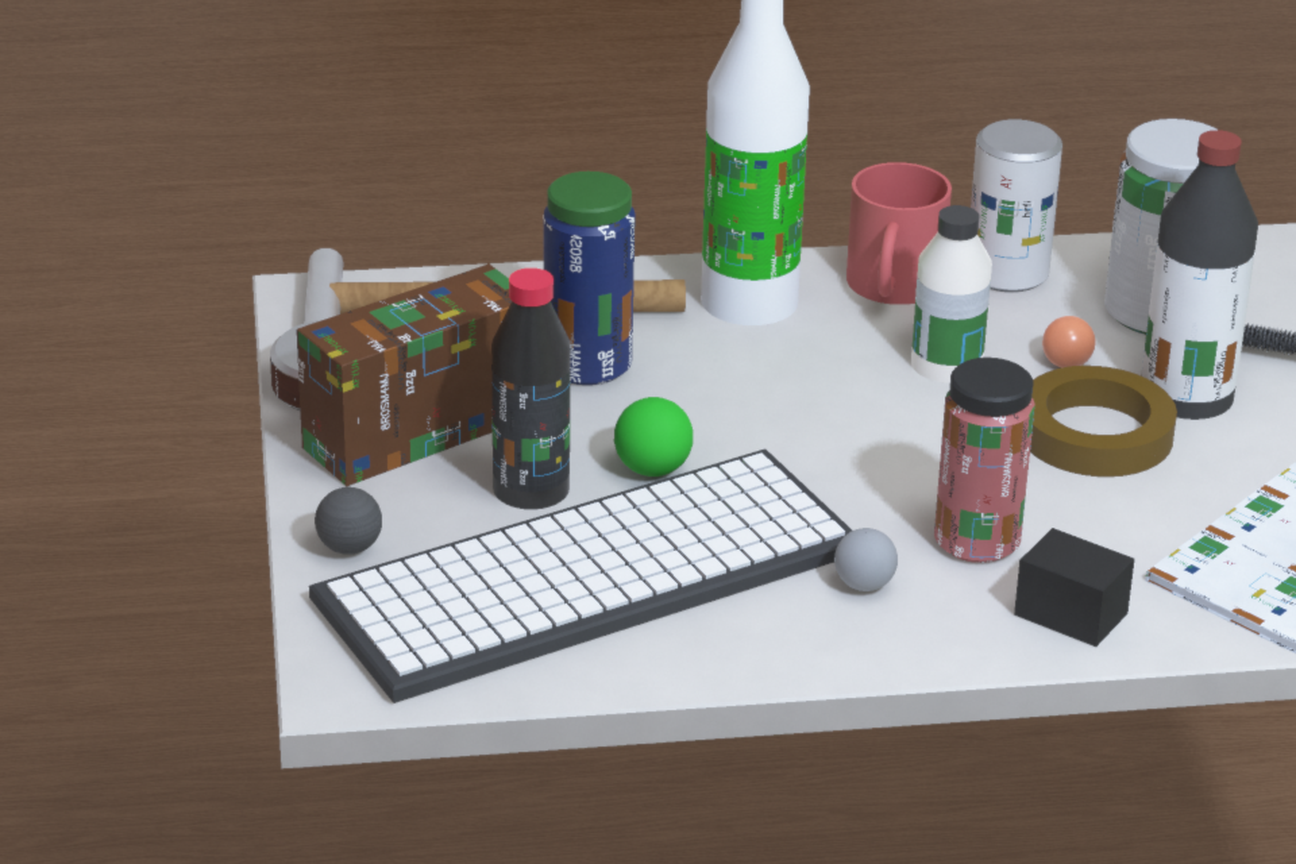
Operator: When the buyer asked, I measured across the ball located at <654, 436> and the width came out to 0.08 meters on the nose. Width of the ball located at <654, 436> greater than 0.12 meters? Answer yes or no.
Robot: No
